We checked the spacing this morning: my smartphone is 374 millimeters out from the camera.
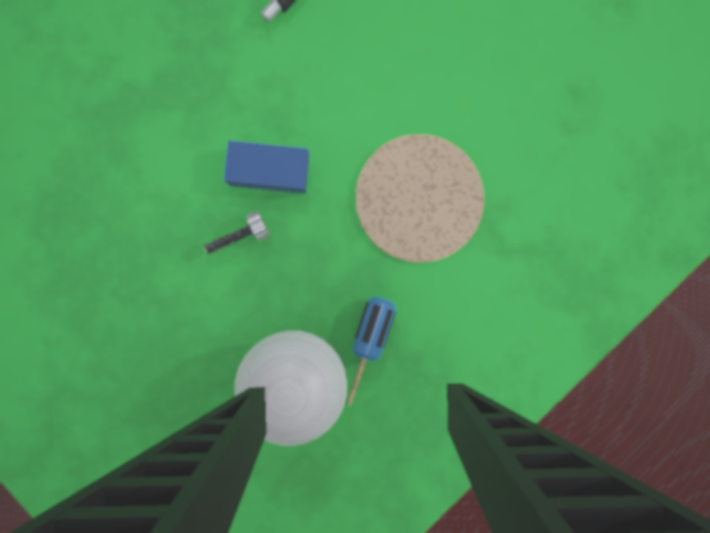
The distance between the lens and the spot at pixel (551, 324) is 341 millimeters.
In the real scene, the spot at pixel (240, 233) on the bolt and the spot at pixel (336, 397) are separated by 123 millimeters, point to point.
